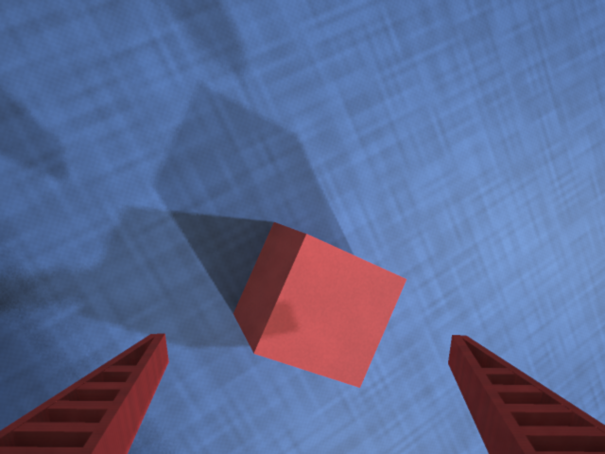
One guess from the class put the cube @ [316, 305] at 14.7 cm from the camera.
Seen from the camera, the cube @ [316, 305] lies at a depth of 12.1 cm.
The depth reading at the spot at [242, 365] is 15.4 cm.
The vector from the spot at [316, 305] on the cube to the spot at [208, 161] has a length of 6.2 cm.
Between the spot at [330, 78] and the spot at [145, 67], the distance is 6.4 cm.
